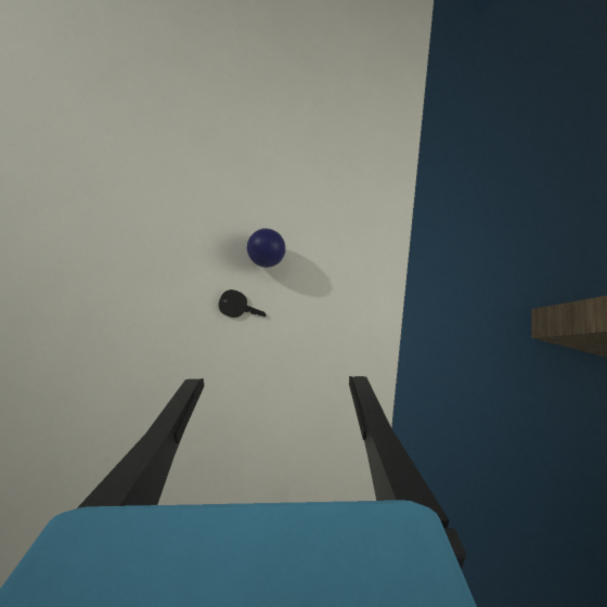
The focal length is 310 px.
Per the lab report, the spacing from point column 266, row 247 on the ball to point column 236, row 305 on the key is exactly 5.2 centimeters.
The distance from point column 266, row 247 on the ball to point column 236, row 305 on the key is 5.2 centimeters.
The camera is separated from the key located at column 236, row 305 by 24.6 centimeters.
